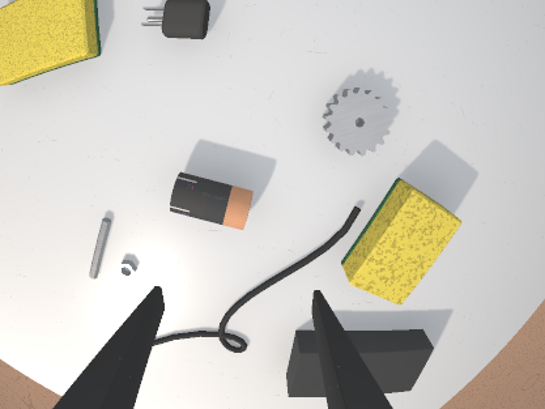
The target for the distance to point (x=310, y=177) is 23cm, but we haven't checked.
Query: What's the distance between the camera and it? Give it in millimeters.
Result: 278
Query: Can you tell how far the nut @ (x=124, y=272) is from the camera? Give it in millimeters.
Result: 301
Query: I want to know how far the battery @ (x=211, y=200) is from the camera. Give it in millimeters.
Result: 249
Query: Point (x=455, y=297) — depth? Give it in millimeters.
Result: 335
